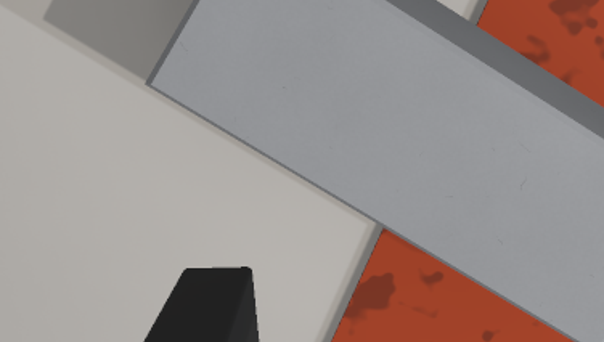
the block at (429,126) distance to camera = 22.8 centimetres
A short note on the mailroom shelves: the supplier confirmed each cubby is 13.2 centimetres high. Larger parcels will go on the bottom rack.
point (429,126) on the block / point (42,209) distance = 11 centimetres
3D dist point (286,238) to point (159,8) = 6.5 centimetres
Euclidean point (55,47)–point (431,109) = 9.6 centimetres
